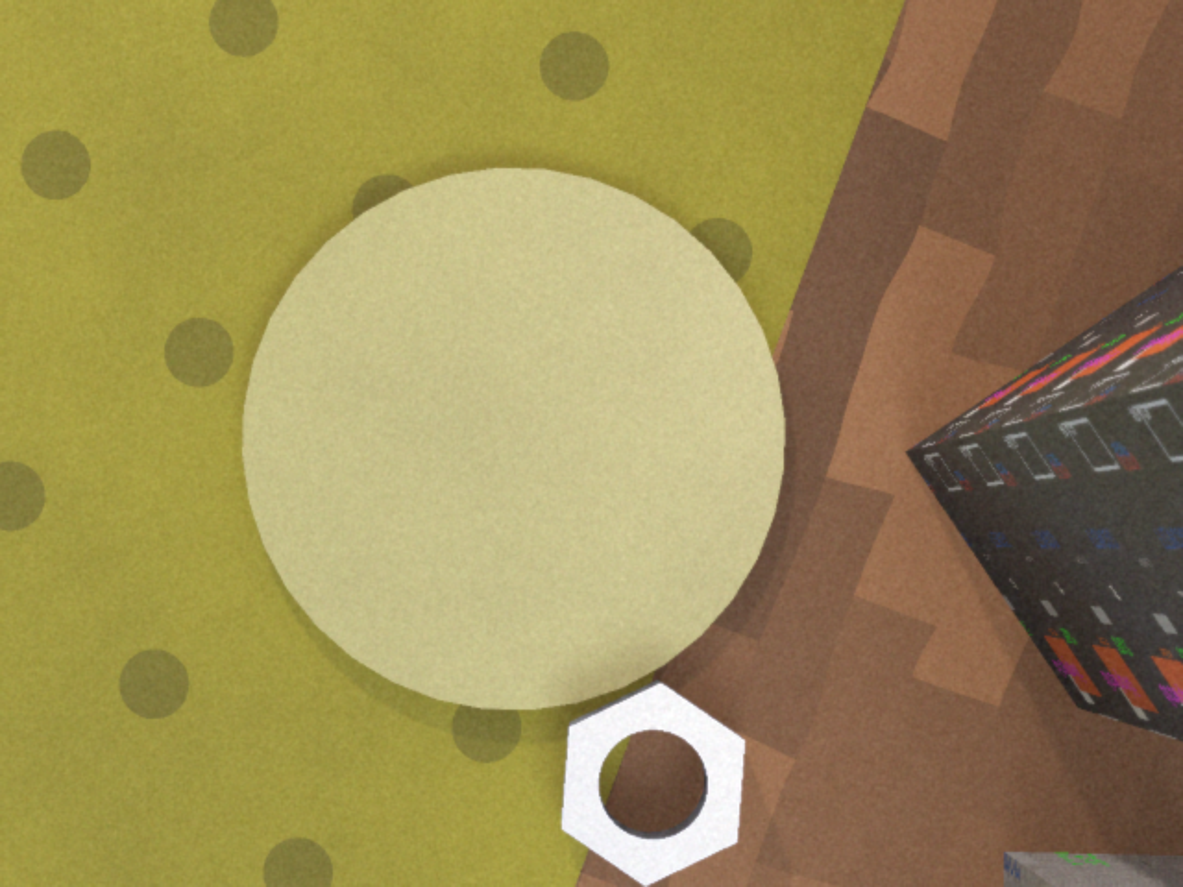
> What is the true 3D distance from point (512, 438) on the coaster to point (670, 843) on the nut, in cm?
Somewhere around 8.1cm.
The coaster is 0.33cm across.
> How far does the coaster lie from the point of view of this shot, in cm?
I'd say 63.9cm.
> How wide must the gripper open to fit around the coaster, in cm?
Roughly 10.1cm. The 0.33cm figure must have the wrong number or unit.
